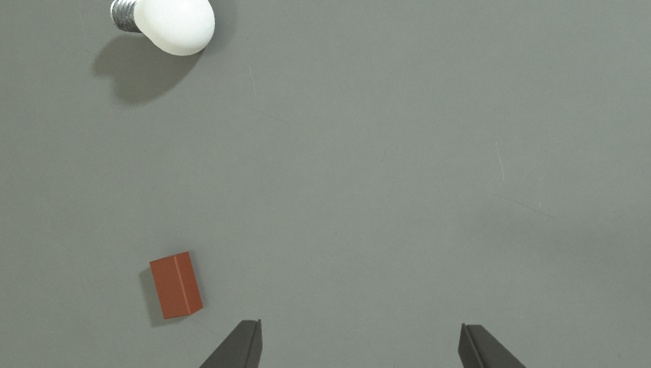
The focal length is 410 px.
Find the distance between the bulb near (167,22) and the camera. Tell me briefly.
Looks like 0.291 m.

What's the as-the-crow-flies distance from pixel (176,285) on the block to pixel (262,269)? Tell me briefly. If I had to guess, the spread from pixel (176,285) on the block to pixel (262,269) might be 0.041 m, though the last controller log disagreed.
About 0.076 m.

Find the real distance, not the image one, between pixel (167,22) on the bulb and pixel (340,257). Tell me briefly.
I get 0.21 m.

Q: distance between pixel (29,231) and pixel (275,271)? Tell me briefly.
Somewhere around 0.292 m.

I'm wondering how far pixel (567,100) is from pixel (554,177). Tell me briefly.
The distance is about 0.047 m.

